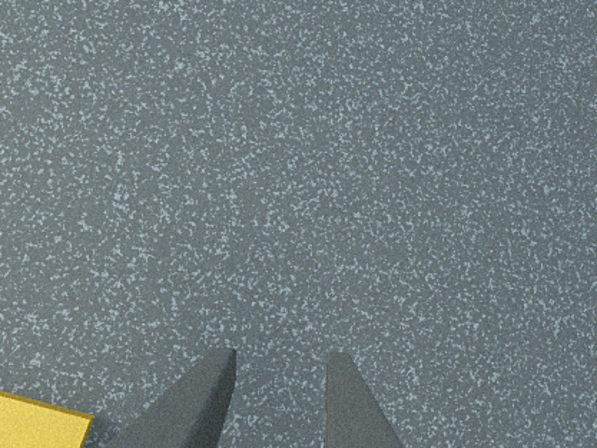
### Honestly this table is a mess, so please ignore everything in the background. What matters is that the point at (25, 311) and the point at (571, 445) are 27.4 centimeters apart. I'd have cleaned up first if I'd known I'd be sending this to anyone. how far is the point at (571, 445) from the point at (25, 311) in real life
27.4 centimeters.

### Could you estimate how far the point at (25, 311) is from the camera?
23 centimeters.

